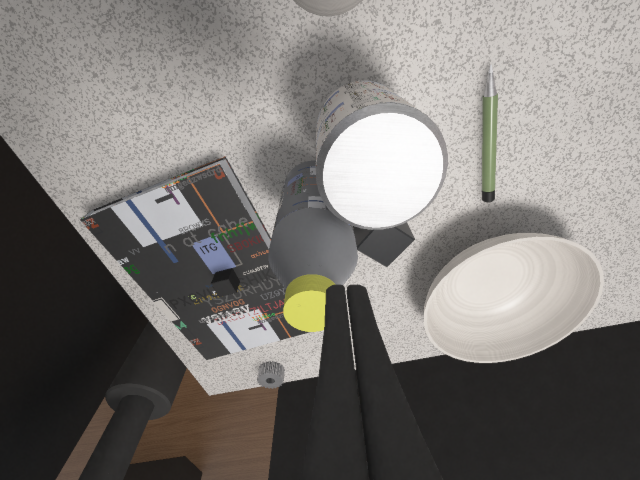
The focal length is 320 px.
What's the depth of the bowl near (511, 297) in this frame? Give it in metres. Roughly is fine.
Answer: 0.37
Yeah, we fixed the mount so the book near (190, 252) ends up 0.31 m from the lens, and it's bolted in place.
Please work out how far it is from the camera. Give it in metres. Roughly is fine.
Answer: 0.31
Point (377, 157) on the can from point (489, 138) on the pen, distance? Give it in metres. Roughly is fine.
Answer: 0.15
